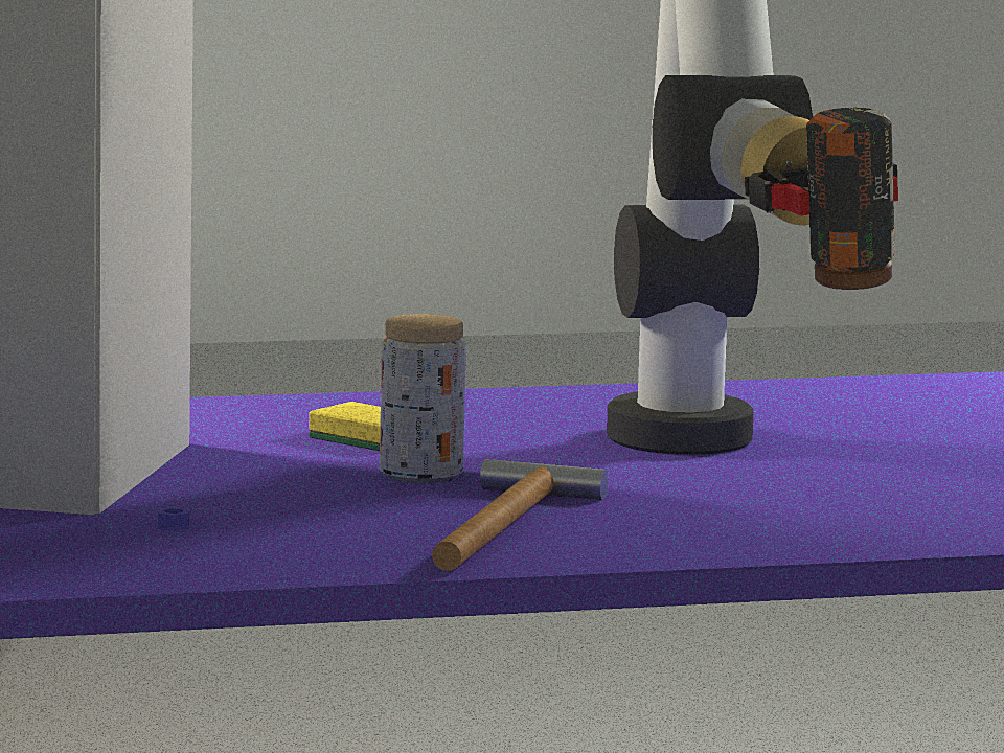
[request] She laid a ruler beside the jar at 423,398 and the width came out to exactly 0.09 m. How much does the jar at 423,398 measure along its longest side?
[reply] 0.18 m
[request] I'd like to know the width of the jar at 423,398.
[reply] 0.09 m
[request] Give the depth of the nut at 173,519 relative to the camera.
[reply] 3.61 m
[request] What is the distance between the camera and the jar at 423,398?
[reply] 3.83 m
